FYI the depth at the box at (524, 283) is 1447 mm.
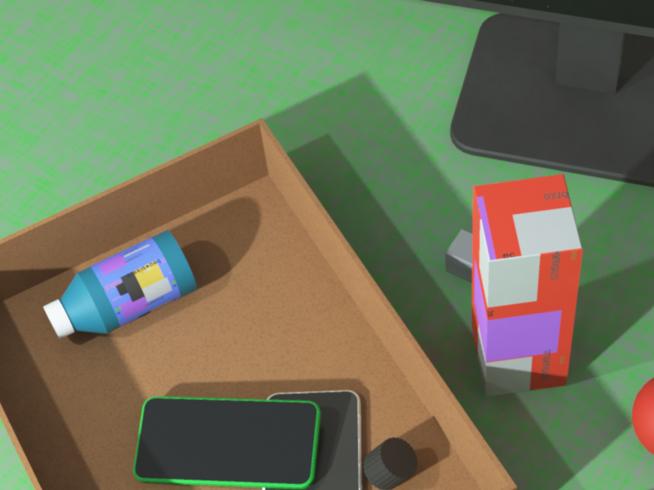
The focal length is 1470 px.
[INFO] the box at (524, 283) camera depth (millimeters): 1447
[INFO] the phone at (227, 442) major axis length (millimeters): 200
